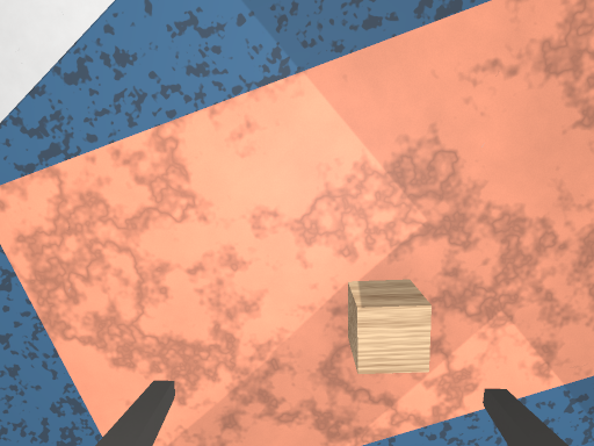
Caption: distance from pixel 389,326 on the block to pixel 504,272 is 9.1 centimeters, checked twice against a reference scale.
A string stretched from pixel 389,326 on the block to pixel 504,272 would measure 9.1 centimeters.
